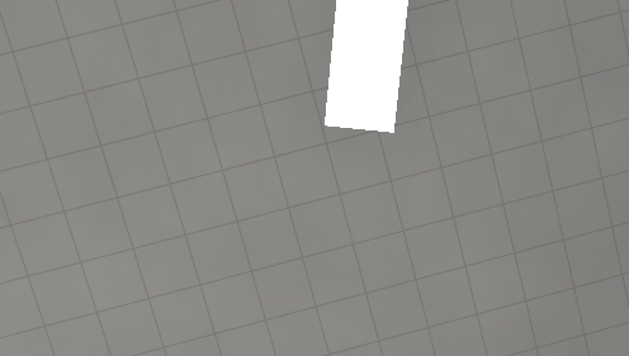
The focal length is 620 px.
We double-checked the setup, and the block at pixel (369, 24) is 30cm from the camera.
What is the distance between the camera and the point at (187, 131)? 33cm
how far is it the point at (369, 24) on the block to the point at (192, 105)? 10.1cm
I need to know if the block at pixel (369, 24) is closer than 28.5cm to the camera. no
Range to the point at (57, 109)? 33cm
